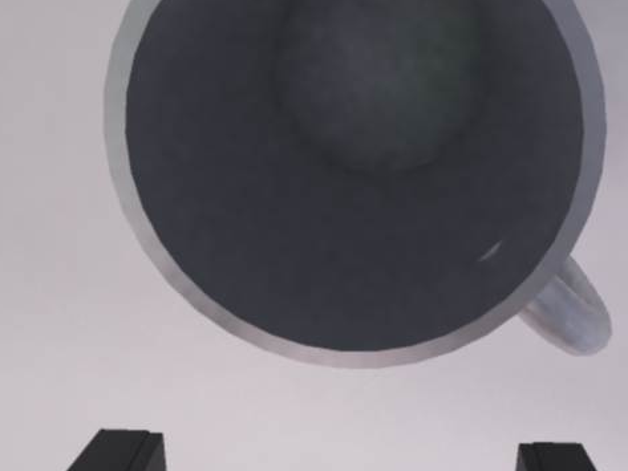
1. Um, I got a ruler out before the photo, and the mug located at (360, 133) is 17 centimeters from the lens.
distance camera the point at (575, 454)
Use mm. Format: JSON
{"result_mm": 78}
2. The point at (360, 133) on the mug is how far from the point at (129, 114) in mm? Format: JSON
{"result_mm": 96}
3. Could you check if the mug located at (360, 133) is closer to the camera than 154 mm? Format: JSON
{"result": false}
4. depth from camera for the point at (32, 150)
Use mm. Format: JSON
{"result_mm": 188}
